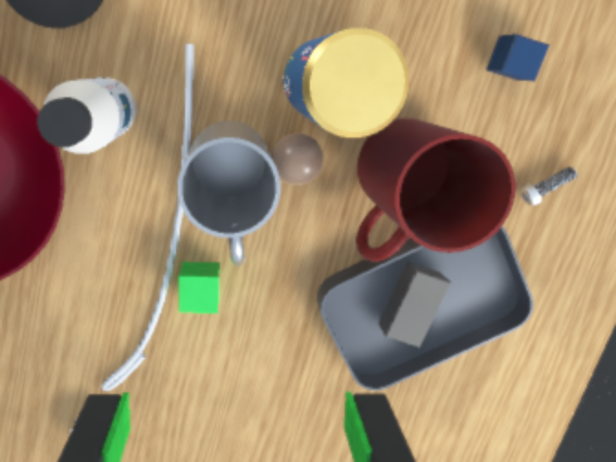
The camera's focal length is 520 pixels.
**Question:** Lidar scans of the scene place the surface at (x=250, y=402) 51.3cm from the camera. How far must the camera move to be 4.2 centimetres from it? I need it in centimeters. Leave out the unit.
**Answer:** 47.1

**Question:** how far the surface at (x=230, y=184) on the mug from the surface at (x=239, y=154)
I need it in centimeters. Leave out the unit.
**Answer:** 2.7

